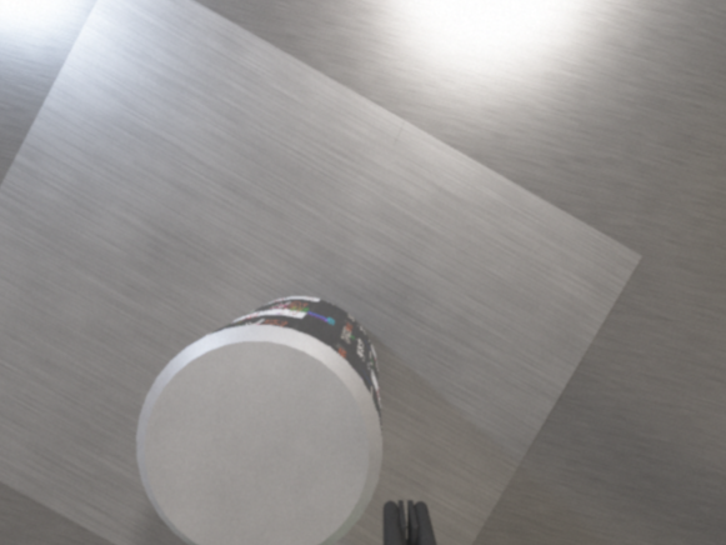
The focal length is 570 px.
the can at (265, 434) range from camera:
165 mm
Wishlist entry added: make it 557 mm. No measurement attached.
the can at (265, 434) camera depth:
165 mm
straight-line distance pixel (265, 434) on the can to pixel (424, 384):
124 mm
